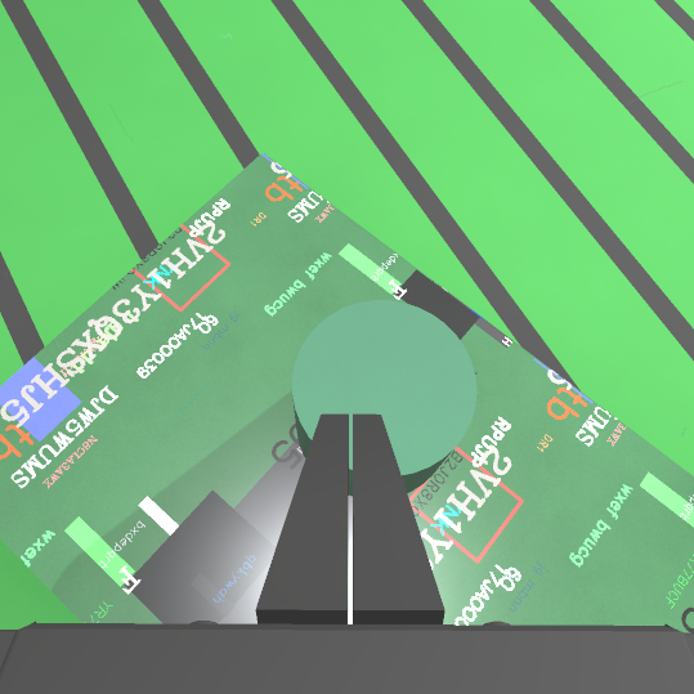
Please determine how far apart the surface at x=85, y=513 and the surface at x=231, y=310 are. 82 mm
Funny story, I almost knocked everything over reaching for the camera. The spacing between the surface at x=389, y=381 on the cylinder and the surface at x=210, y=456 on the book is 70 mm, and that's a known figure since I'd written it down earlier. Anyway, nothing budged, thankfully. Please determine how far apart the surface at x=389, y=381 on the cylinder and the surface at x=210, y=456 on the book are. 70 mm
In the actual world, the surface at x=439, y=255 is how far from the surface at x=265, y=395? 99 mm
